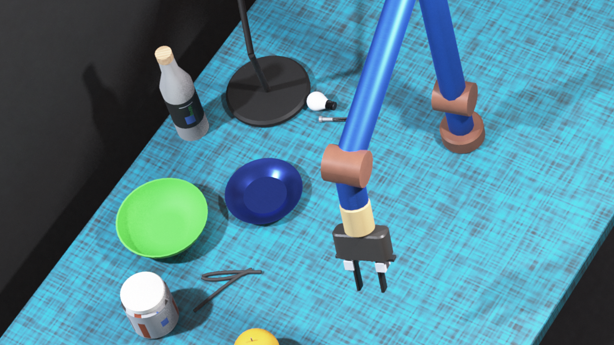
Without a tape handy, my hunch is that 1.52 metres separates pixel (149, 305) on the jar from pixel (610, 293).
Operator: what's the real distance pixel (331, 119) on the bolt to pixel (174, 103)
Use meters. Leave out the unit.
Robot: 0.29
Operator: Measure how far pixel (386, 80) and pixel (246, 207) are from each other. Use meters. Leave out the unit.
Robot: 0.56
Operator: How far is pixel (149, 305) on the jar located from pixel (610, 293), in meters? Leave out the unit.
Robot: 1.22
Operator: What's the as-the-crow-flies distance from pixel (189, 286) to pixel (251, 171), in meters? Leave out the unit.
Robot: 0.25
